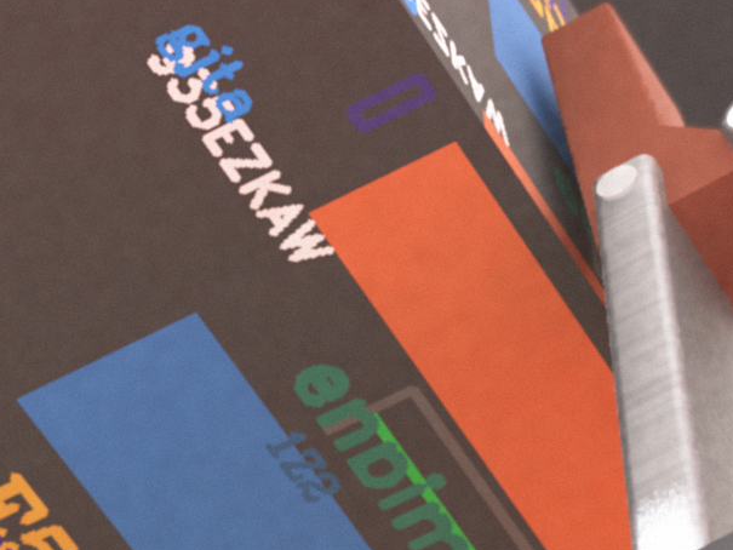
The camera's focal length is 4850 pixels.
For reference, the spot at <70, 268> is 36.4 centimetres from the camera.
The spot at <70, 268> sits 36.4 centimetres from the camera.
